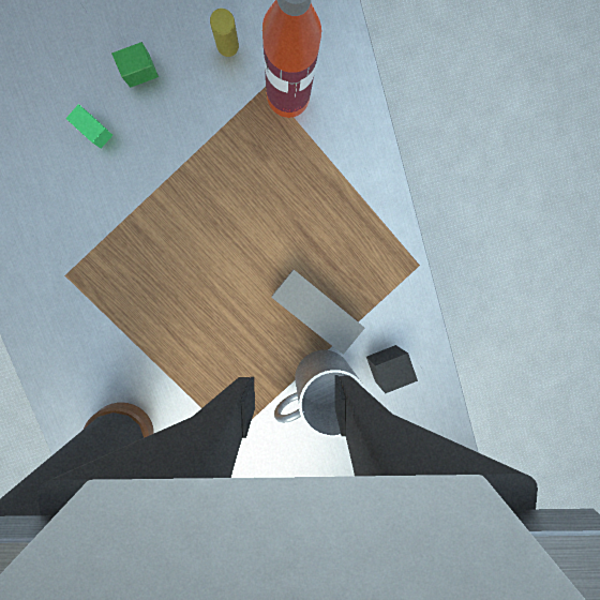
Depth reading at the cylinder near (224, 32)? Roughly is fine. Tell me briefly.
About 39 cm from the camera.
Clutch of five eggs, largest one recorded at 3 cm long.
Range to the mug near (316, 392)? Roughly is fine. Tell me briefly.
Depth: 48 cm.
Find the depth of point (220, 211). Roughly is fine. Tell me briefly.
Close to 45 cm.
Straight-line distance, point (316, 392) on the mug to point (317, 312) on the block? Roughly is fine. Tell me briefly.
The distance is about 13 cm.
